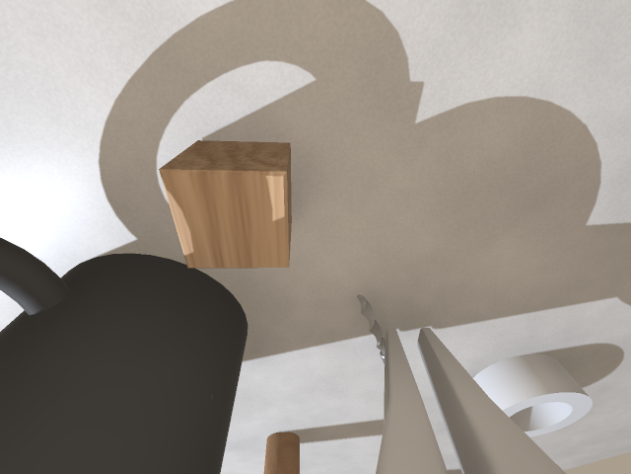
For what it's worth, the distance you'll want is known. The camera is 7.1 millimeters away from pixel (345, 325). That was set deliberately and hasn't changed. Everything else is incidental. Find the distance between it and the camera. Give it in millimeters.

7.1 millimeters can't be right. It looks like about 116 millimeters.

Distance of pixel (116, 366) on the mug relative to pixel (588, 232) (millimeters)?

The distance is about 151 millimeters.

